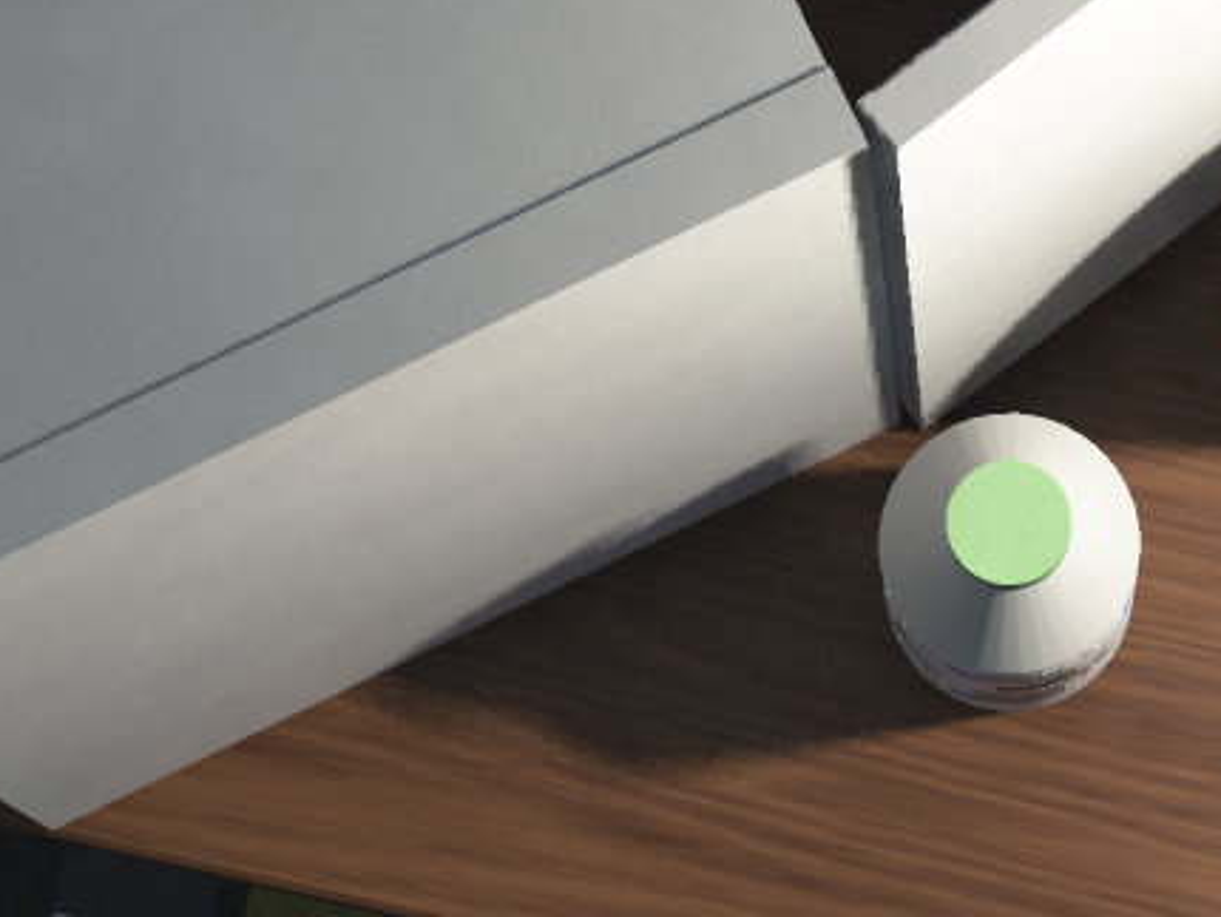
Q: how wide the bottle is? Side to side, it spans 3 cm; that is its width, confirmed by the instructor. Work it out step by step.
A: Physical size = 3.0 cm (given)
There's nothing to calculate: the width is 3.0 cm.
